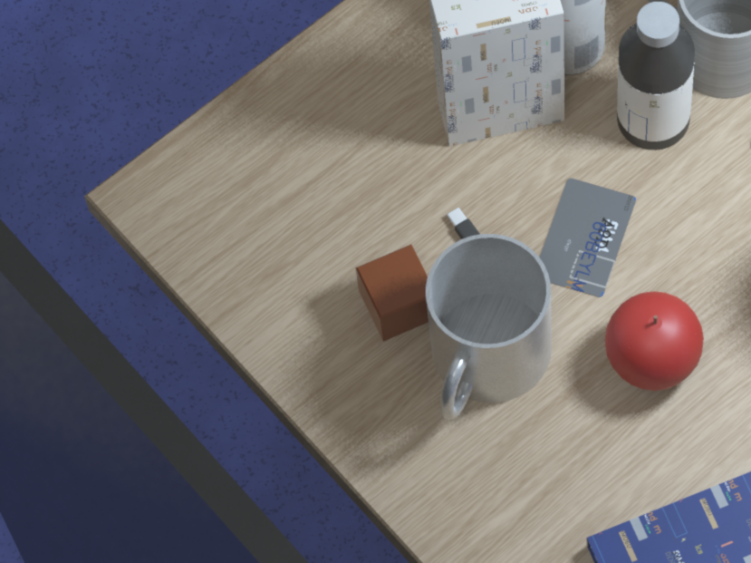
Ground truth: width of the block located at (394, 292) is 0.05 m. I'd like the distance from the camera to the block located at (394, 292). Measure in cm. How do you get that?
Real span ≈ 5.0 cm (as stated)
Endpoints: (366, 305), (427, 279)
Apparent span = sqrt((427 - 366)^2 + (305 - 279)^2) = 66 px
Focal length ≈ 3160 px
Distance = focal length * real span / apparent span = 3160 * 5.0 / 66 = 239.4 cm
